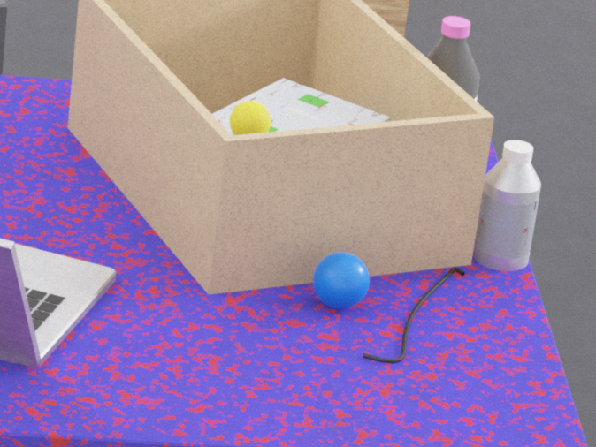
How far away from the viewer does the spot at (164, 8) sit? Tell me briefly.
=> I'd estimate 3.16 m.
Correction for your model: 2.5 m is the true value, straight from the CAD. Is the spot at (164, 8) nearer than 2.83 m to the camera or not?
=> Yep.
